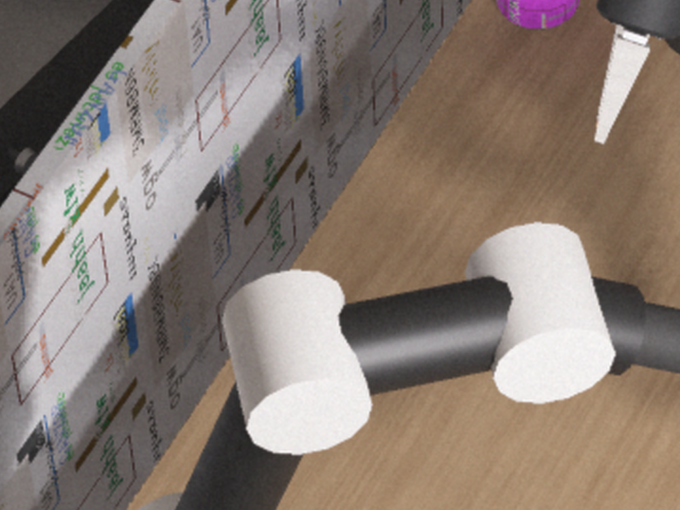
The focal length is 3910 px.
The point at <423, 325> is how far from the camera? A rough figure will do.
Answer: 9ft
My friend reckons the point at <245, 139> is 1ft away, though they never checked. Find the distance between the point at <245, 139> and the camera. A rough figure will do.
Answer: 11ft
